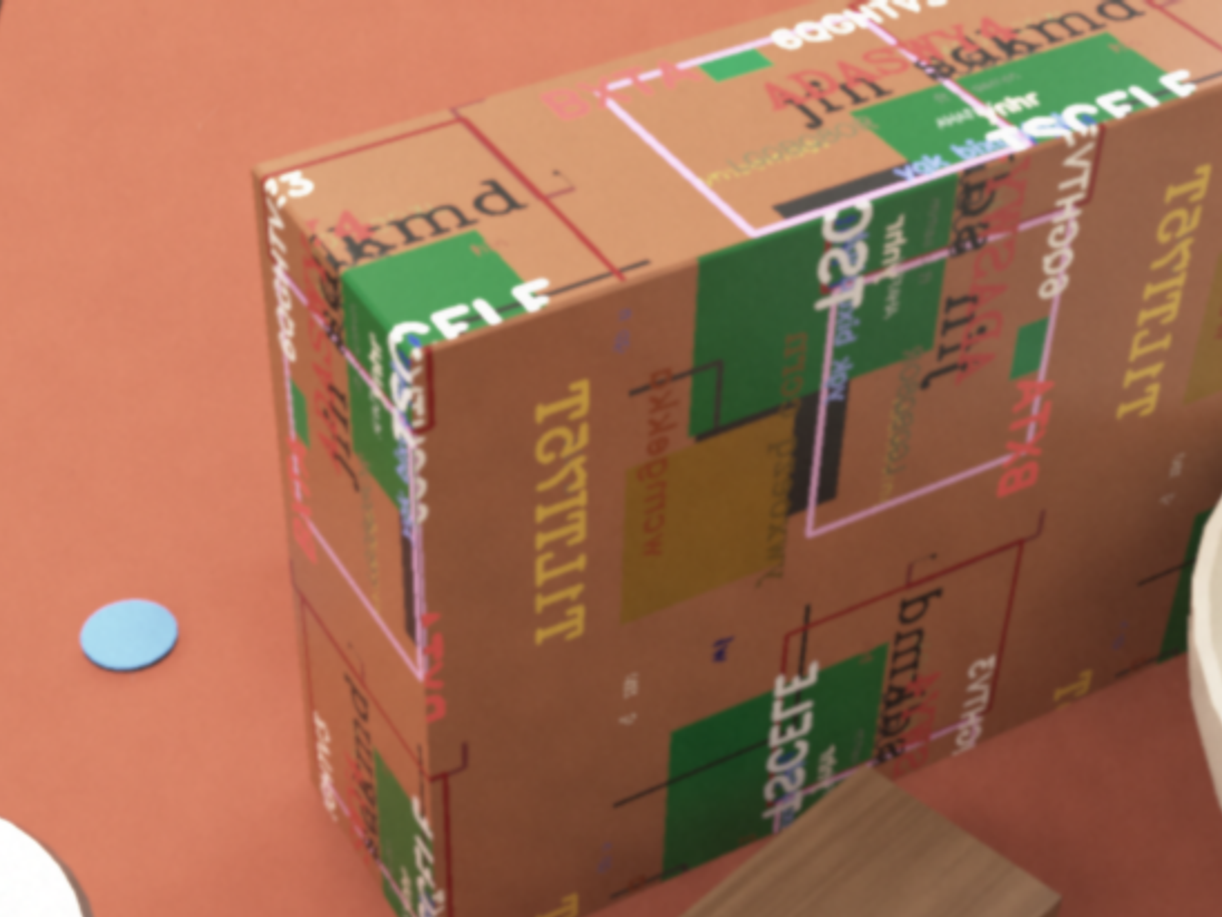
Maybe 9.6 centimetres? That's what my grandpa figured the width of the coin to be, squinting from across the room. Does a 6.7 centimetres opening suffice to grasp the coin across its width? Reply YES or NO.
YES

